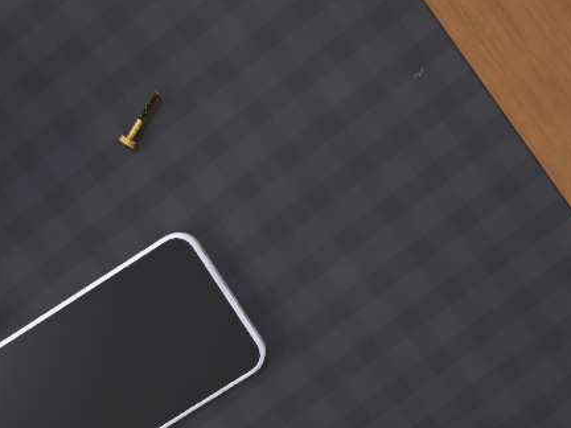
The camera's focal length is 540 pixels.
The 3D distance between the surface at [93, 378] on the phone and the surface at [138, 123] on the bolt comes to 11.8 cm.
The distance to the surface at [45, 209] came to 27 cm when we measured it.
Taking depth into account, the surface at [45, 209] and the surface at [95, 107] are 5.6 cm apart.
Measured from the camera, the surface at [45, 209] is 27 cm away.
